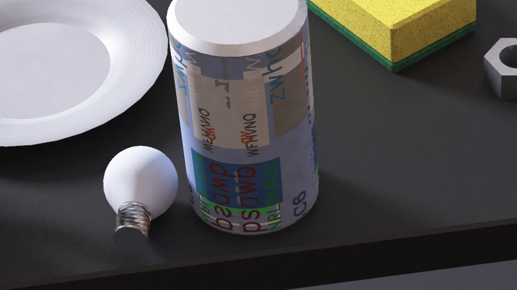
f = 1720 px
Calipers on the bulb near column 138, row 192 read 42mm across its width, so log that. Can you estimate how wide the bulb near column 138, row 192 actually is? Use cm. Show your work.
Actual size = 4.2 cm (your figure)
Answer: 4.2 cm
